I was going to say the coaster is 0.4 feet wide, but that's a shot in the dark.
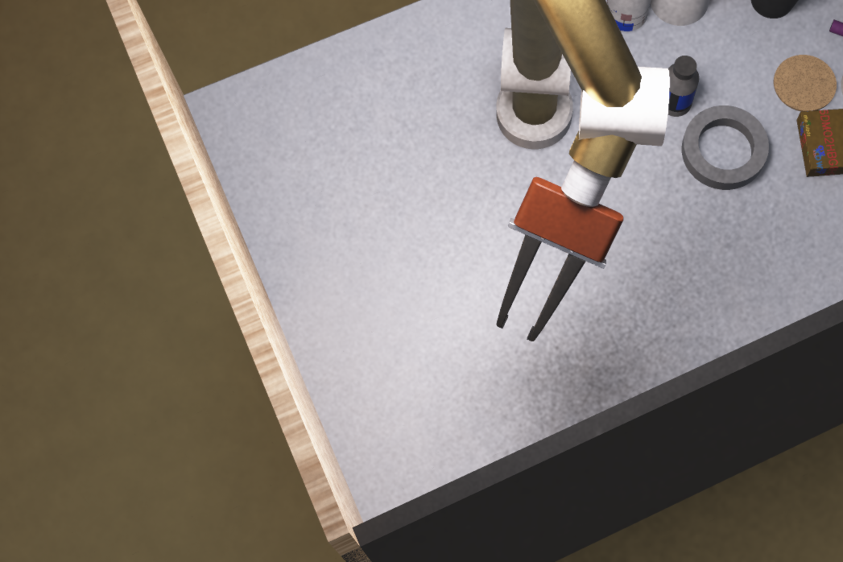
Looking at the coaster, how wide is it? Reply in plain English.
About 0.3 feet.
